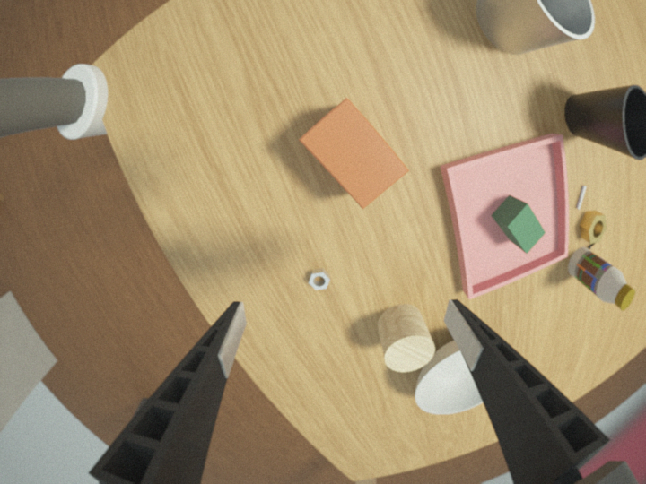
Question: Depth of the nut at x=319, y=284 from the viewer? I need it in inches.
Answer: approximately 11.7 in

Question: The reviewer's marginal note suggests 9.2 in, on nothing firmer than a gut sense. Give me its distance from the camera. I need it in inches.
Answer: approximately 11.7 in

